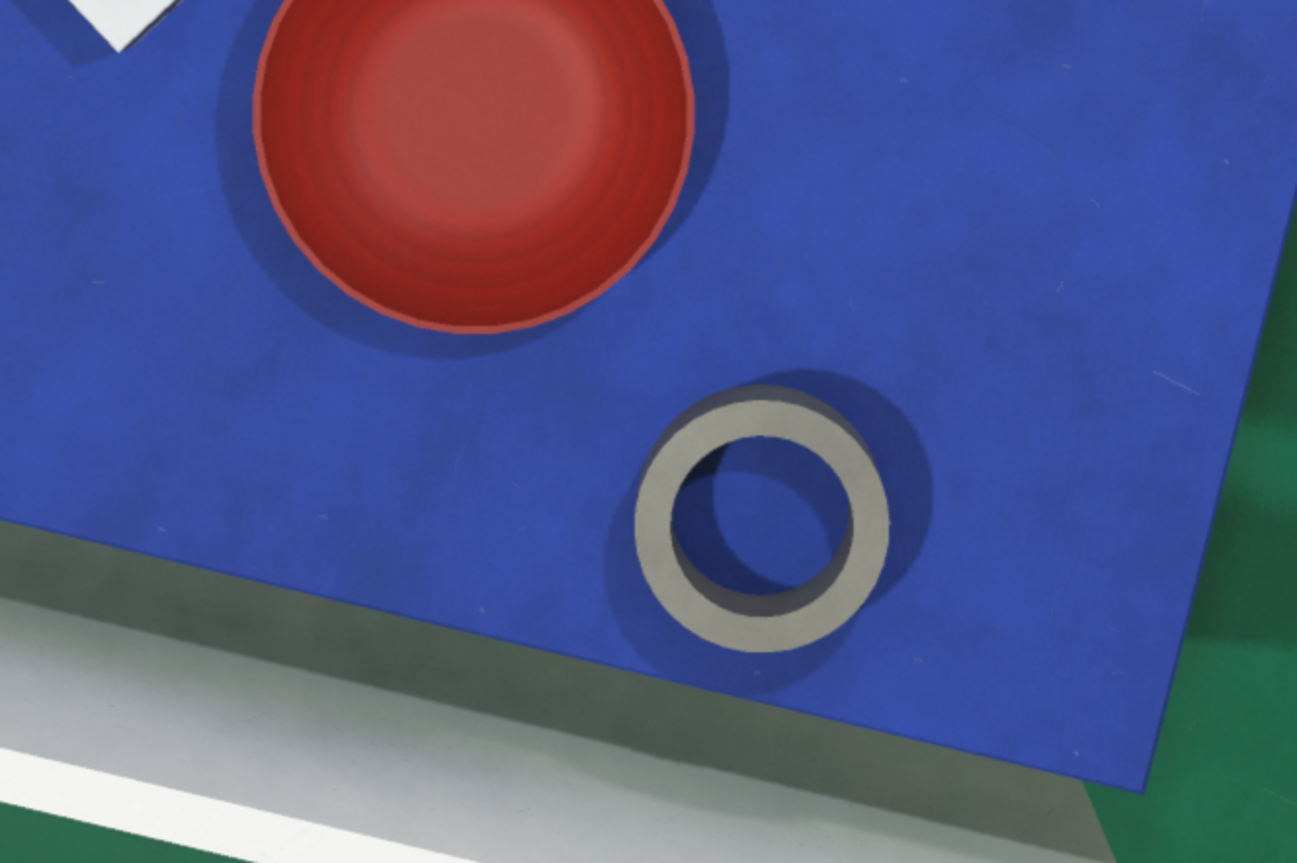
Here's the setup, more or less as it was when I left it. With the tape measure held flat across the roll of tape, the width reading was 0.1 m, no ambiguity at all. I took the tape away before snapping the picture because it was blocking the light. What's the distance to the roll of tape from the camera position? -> 1.53 m
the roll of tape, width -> 0.1 m
